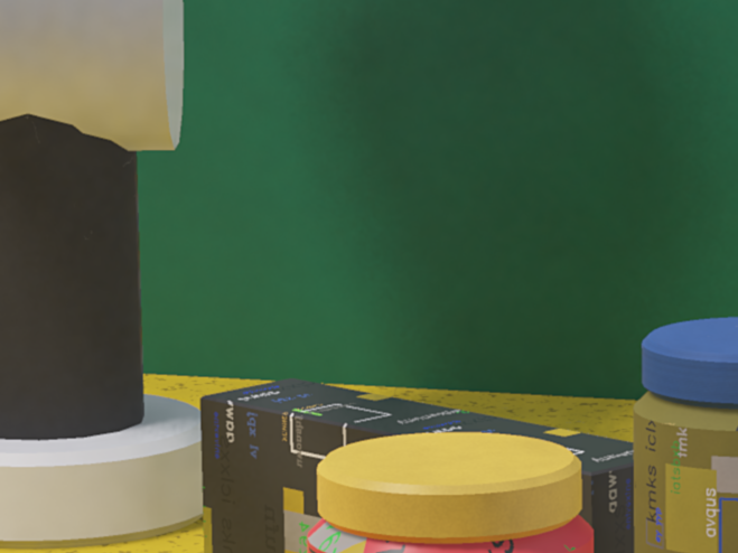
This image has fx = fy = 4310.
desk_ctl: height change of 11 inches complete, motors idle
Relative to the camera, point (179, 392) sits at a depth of 71 inches.
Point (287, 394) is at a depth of 53 inches.
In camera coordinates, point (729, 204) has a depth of 69 inches.
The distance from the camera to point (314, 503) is 51 inches.
